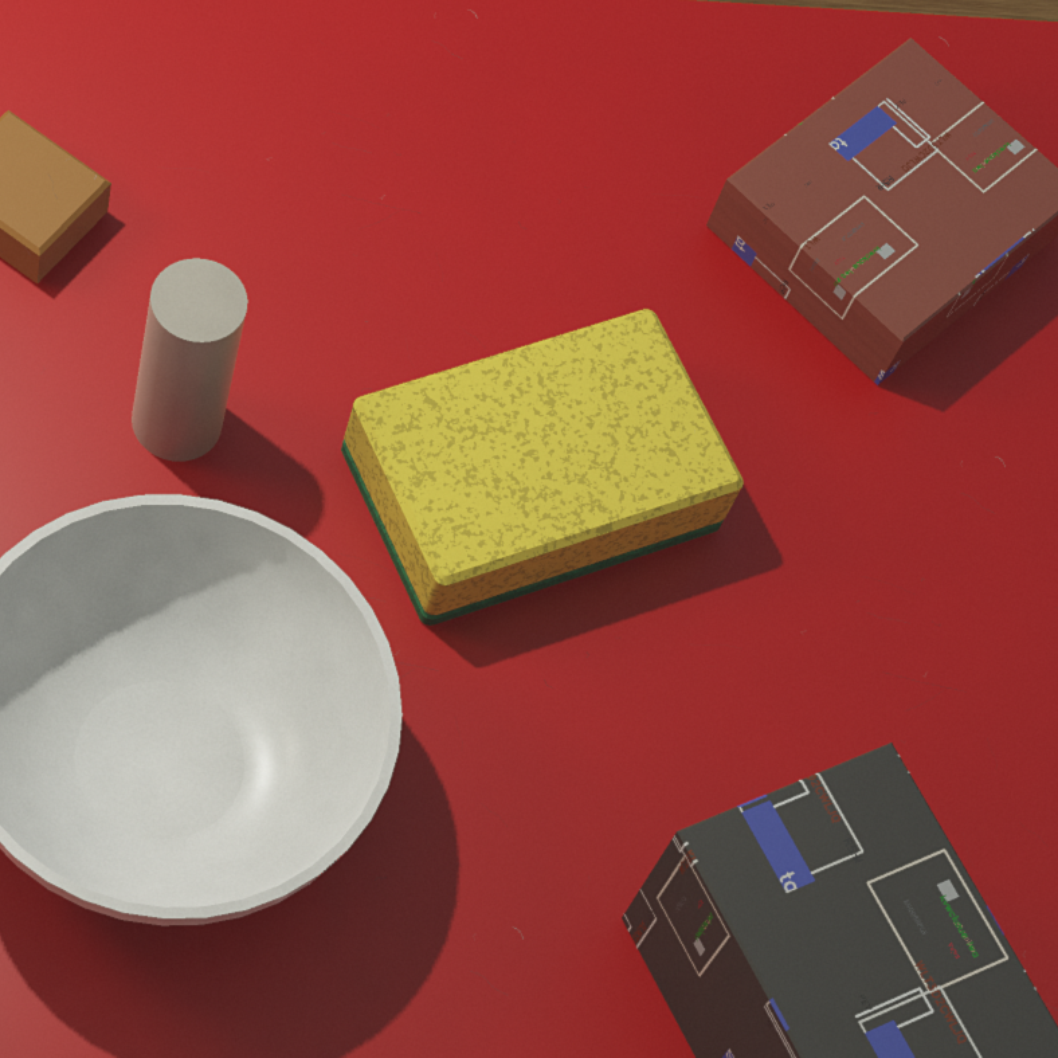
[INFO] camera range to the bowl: 85.1 cm.
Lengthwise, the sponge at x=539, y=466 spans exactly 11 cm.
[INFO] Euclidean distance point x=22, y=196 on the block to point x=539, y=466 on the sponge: 18.9 cm.
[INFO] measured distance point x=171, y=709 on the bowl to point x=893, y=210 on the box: 29.6 cm.
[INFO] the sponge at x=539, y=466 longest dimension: 11 cm.
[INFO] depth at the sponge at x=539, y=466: 94.4 cm.
